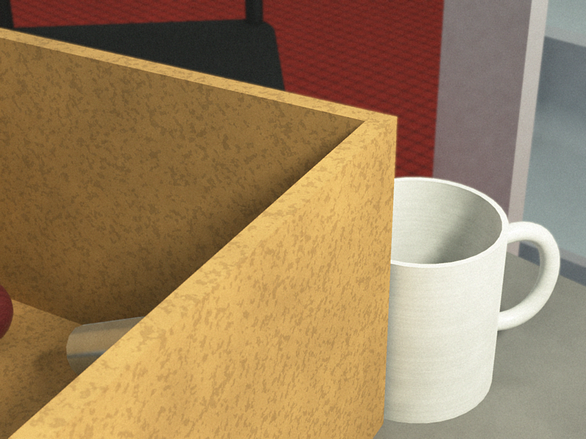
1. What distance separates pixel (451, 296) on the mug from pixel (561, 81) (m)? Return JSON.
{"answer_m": 1.147}
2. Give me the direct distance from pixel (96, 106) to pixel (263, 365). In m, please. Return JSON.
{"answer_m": 0.187}
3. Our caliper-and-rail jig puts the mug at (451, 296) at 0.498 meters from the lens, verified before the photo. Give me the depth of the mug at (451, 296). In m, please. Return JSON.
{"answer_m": 0.498}
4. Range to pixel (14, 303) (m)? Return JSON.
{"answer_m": 0.622}
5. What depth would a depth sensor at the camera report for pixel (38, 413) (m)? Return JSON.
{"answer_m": 0.291}
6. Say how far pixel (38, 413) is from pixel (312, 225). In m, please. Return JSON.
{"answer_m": 0.141}
